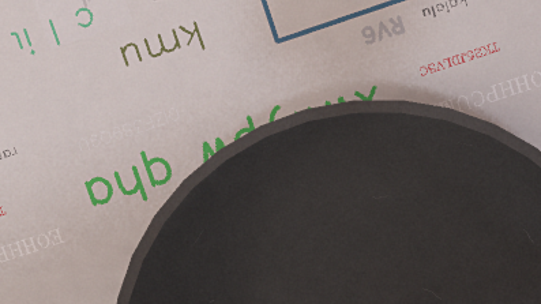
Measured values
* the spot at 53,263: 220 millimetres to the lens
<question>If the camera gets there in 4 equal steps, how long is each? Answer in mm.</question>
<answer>Going by the figure you gave, it's 55 millimetres.</answer>
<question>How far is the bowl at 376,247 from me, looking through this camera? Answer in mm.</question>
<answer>That's 214 millimetres.</answer>
